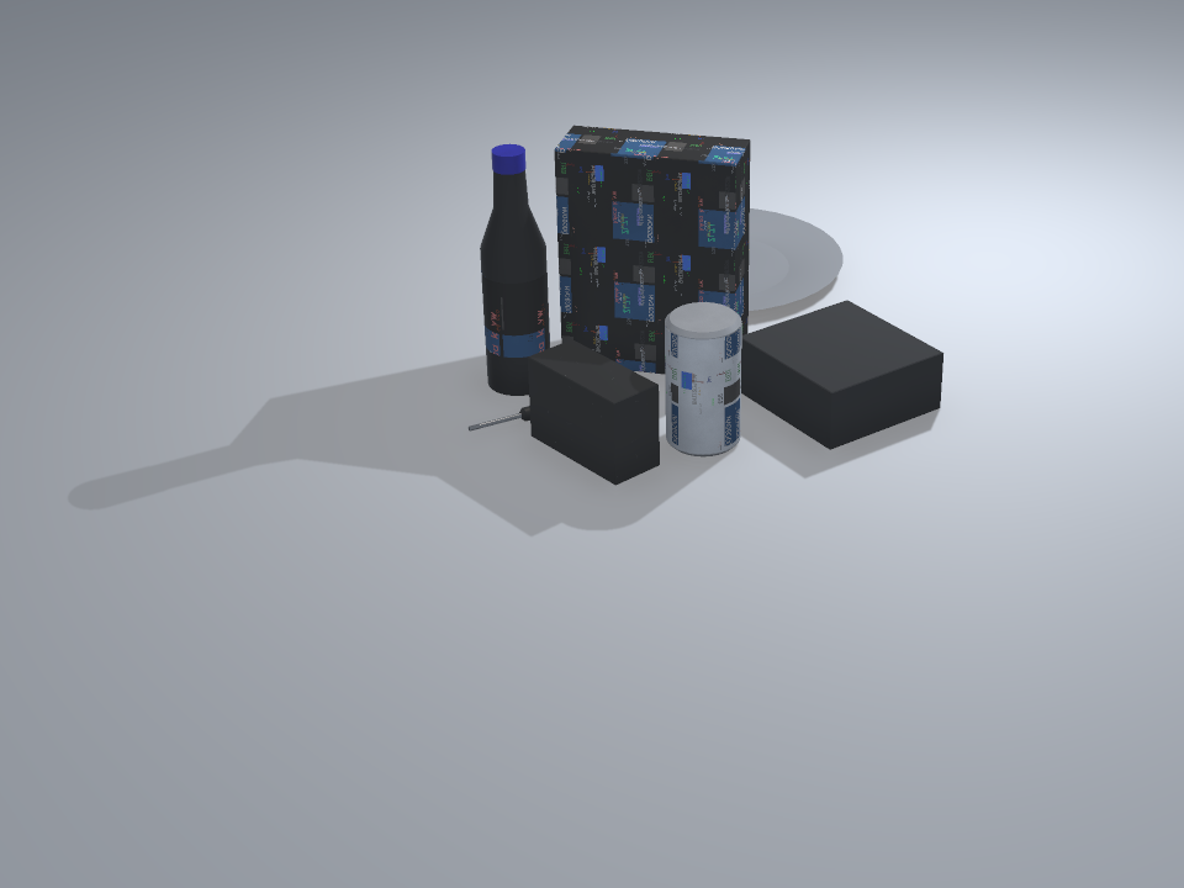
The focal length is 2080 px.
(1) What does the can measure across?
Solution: Approx. 6 cm.
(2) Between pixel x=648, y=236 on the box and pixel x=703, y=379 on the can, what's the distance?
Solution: Approx. 18 cm.
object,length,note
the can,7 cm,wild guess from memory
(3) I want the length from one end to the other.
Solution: Approx. 13 cm.
